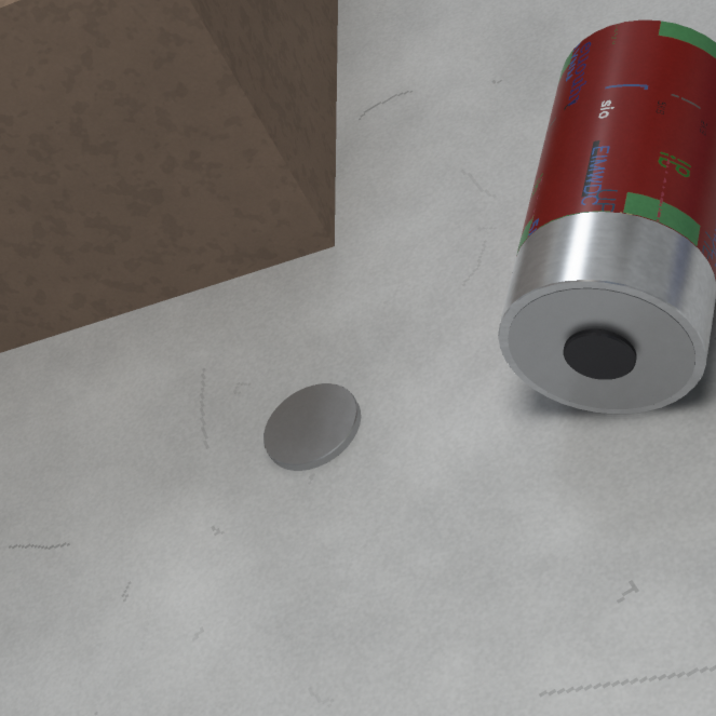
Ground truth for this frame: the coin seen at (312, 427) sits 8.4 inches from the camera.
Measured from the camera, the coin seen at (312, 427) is 8.4 inches away.
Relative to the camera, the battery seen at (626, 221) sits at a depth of 7.2 inches.
